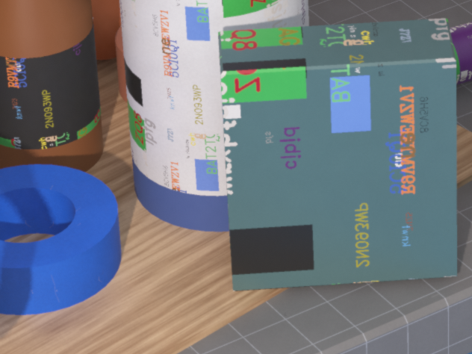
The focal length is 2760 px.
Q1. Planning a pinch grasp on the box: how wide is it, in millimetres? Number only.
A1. 74

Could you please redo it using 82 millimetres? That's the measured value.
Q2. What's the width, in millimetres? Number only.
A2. 82

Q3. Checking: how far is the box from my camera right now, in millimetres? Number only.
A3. 979

